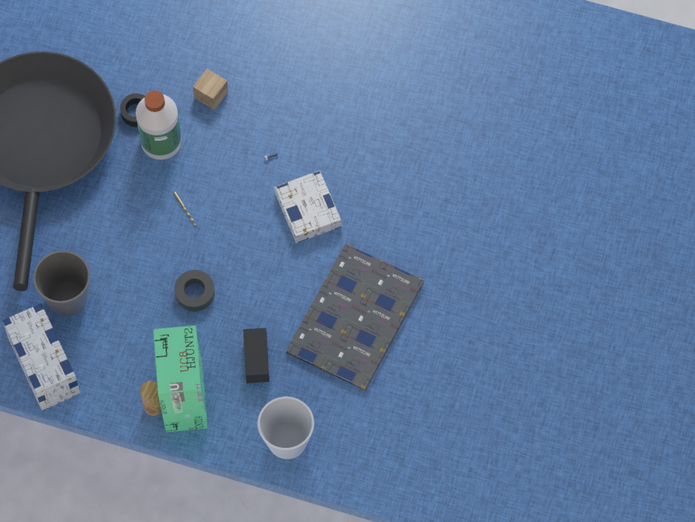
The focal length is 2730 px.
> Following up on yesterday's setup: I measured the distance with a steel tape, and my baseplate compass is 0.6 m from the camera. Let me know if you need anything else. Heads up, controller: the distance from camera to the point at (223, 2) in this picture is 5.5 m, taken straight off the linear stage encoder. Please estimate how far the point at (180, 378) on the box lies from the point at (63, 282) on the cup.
Approximately 0.42 m
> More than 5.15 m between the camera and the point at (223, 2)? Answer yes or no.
Yes
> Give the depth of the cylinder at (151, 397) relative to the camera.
Approximately 5.08 m
